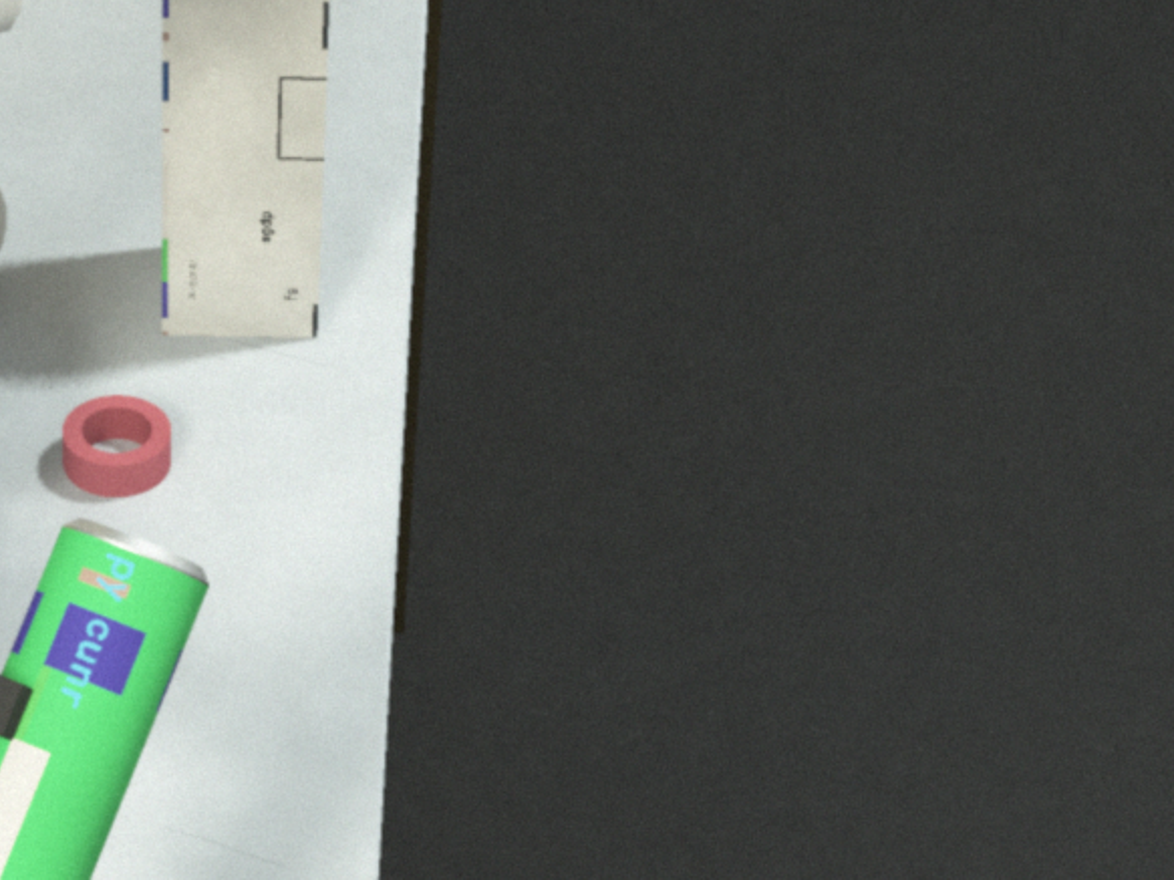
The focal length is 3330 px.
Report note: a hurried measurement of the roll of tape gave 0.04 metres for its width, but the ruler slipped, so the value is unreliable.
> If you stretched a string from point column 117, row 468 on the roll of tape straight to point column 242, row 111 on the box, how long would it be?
I'd say 0.17 metres.
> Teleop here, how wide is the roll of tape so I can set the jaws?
Looks like 0.05 metres.
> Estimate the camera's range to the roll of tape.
About 1.48 metres from the camera.
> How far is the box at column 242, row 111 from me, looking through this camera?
About 1.51 metres.
